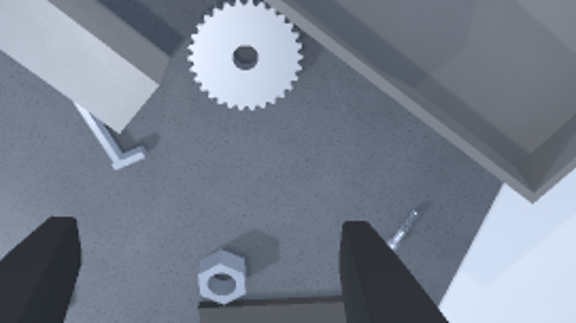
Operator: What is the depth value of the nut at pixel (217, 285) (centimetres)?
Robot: About 36 centimeters
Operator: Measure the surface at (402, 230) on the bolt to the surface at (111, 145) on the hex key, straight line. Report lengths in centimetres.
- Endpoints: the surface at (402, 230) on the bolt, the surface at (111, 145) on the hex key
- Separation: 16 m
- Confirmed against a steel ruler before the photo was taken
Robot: Roughly 16.2 centimeters. The 16 m figure must have the wrong number or unit.
